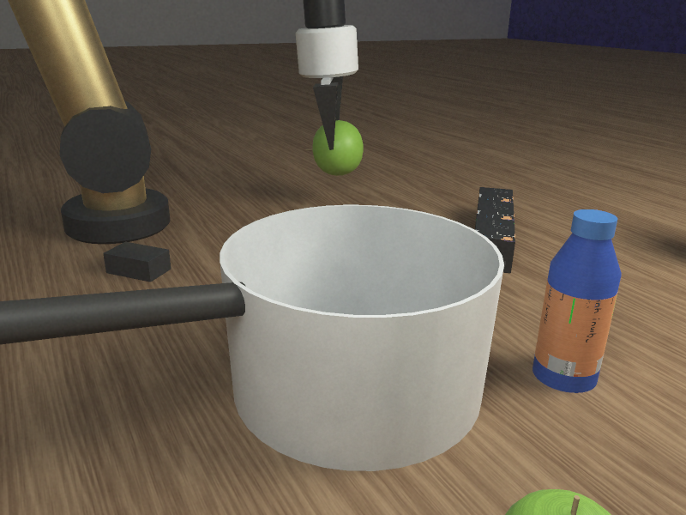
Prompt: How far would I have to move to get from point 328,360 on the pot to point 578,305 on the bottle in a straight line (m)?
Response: 0.202

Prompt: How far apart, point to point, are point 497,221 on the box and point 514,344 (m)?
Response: 0.213

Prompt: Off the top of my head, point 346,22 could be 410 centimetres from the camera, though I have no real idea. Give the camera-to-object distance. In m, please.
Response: 4.105

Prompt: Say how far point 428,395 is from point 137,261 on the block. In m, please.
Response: 0.382

